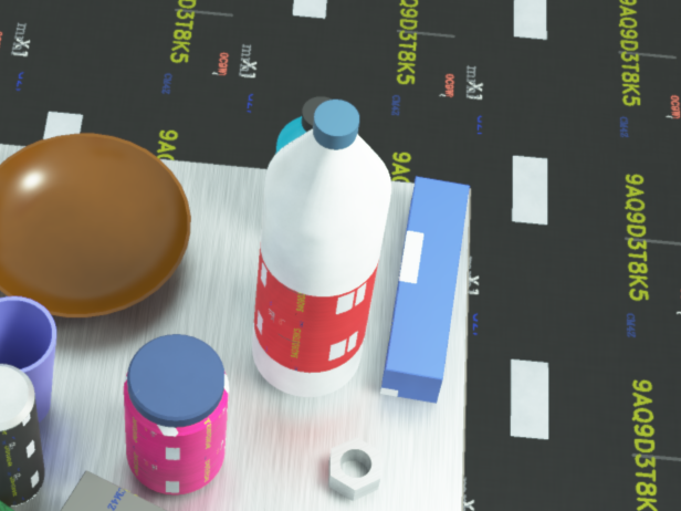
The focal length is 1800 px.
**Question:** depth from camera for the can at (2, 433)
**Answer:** That's 1.25 m.

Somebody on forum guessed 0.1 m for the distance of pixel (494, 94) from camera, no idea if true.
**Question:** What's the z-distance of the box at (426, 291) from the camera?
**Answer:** The box at (426, 291) sits about 1.44 m away.

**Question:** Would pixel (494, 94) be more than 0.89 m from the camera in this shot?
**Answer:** yep

